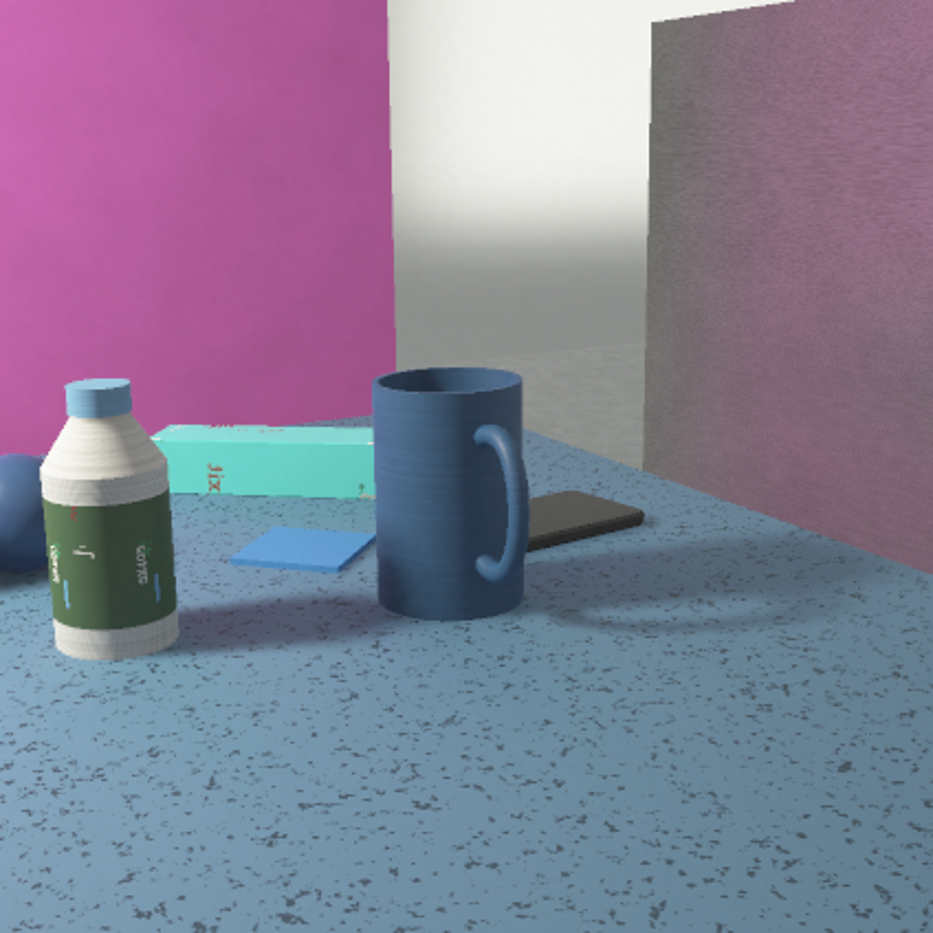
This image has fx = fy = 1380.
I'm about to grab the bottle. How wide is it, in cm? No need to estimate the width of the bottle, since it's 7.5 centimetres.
7.5

